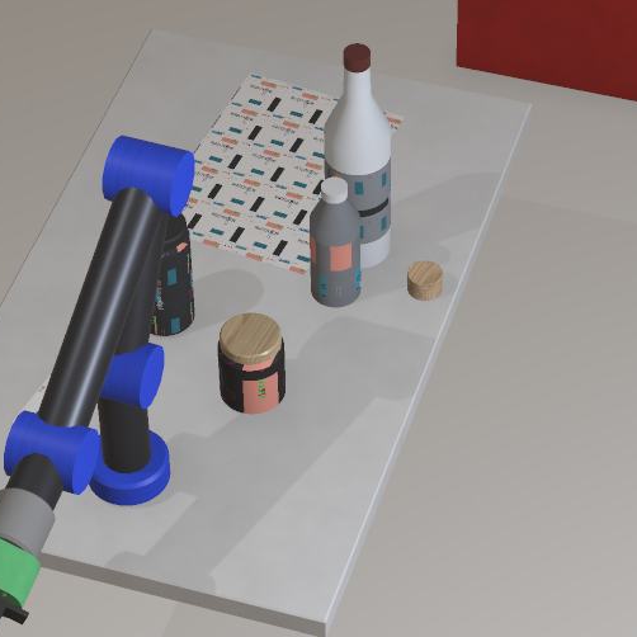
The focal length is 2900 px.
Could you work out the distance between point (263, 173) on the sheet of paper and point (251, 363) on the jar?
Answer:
1.3 feet
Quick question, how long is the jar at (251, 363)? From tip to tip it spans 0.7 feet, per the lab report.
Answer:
0.7 feet
